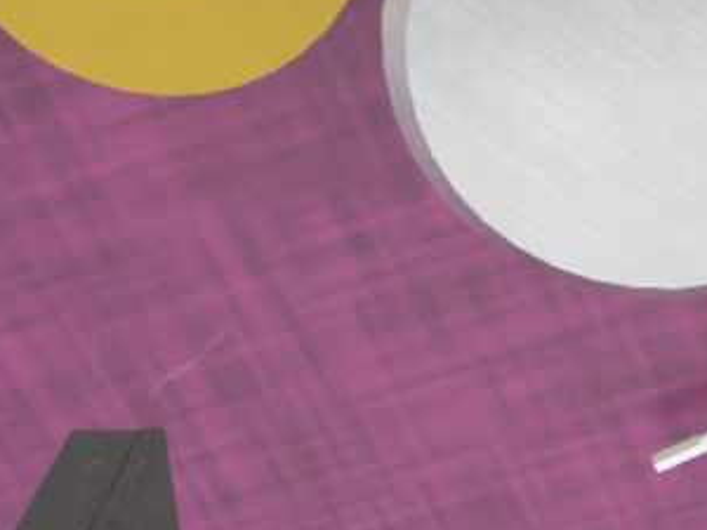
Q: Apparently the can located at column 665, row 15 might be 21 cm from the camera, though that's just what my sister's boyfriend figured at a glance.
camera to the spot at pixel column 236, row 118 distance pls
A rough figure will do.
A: about 30 cm
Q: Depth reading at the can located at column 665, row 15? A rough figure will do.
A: about 24 cm
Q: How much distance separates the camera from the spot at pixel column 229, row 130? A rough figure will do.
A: about 30 cm
